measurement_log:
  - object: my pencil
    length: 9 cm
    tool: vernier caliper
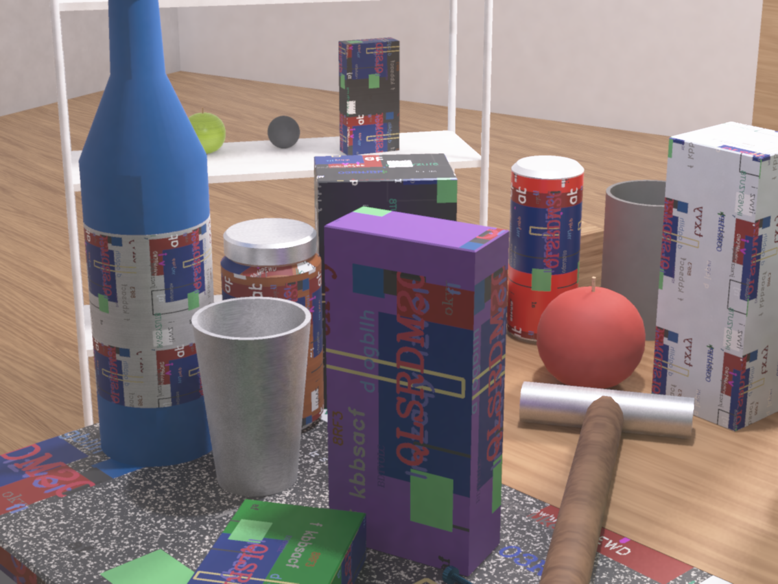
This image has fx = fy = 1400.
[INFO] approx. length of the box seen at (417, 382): 19 cm.
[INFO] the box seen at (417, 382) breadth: 9 cm.
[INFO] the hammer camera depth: 82 cm.
